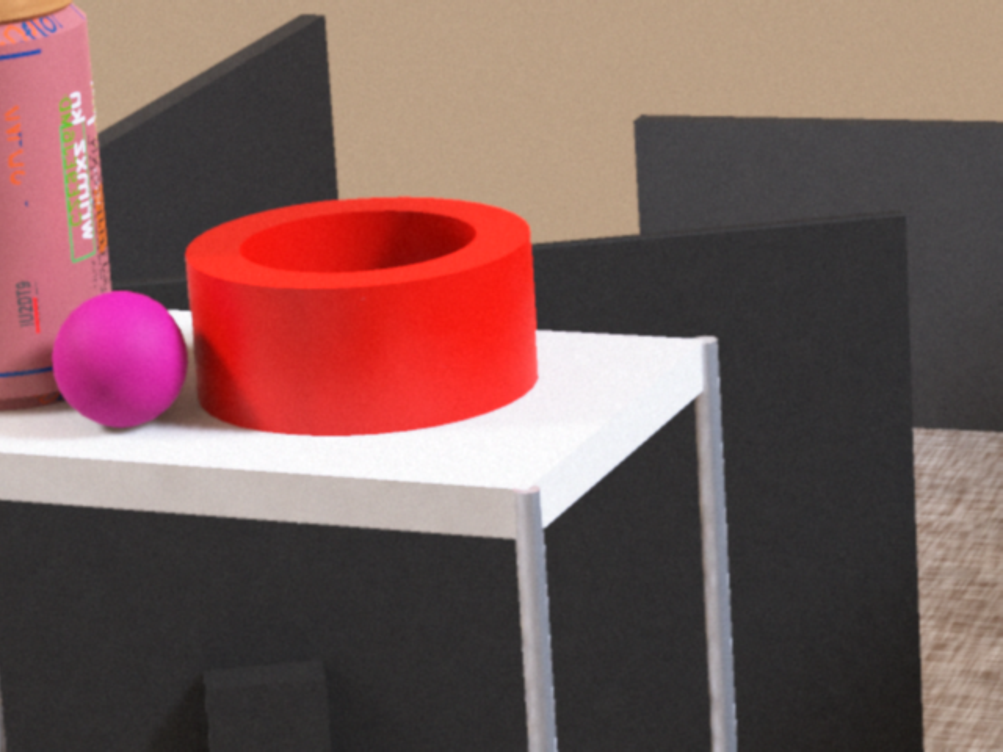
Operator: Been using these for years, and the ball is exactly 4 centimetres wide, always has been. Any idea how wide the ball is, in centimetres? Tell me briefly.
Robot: 4 centimetres
